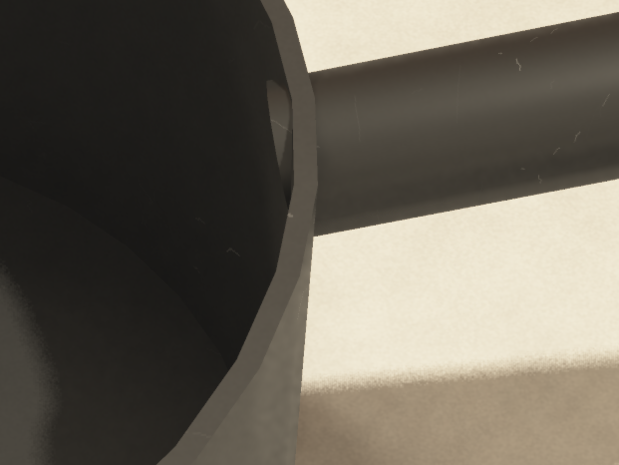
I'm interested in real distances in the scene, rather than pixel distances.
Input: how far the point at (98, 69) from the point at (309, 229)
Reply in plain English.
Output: Roughly 3.8 inches.
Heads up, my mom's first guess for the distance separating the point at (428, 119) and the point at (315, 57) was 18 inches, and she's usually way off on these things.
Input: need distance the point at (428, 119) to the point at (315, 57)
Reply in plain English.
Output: Straight line: 5.5 inches.
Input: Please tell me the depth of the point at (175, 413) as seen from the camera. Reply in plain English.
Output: Estimated at 15.9 inches.
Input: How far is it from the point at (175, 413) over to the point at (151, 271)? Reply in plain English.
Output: Estimated: 1.2 inches.
